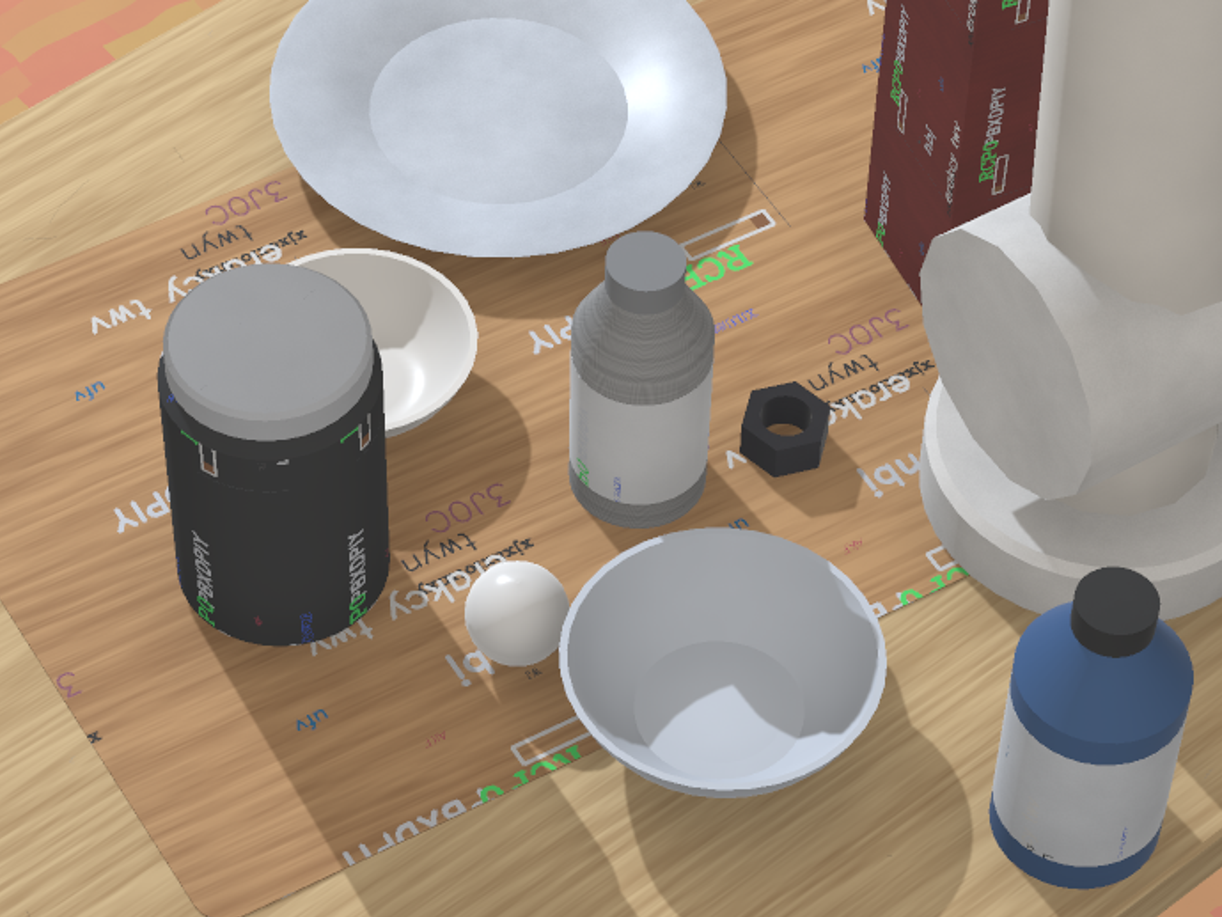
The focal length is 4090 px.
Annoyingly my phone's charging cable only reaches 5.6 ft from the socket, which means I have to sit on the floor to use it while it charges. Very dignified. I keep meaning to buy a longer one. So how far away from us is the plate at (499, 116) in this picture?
5.6 ft

